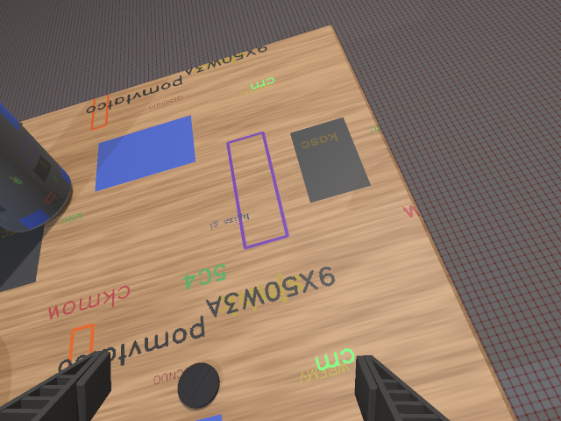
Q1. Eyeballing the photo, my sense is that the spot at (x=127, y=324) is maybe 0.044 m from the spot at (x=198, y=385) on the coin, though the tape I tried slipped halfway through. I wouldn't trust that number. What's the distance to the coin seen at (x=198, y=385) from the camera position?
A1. 0.214 m

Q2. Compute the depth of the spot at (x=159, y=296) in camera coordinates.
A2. 0.248 m

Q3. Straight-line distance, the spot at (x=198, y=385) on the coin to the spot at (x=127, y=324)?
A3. 0.056 m

